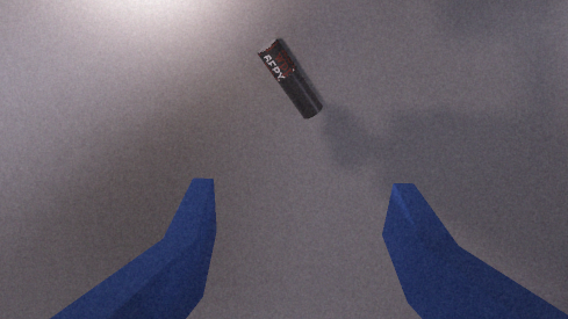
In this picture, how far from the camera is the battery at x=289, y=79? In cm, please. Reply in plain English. It's 21.3 cm away.
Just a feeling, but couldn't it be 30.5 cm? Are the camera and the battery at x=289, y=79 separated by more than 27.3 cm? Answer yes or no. No.
